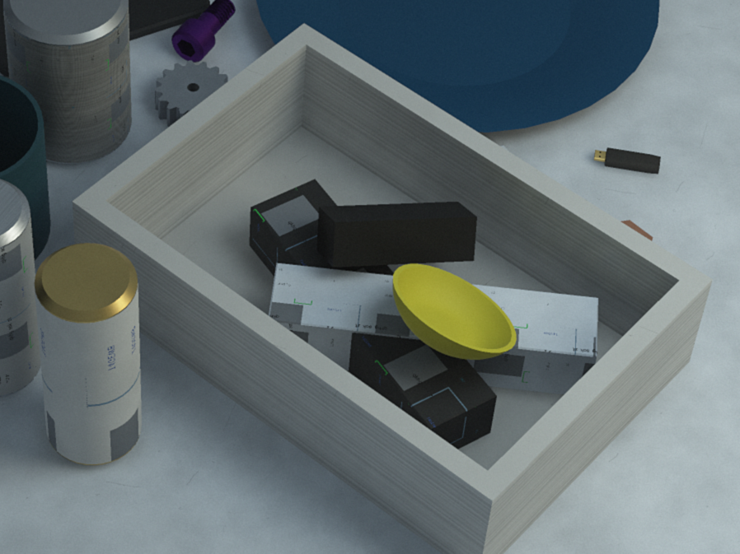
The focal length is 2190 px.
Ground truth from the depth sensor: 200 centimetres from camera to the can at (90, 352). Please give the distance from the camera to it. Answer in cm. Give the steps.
Depth = 200.0 cm (your figure)
So the depth is 200.0 cm.
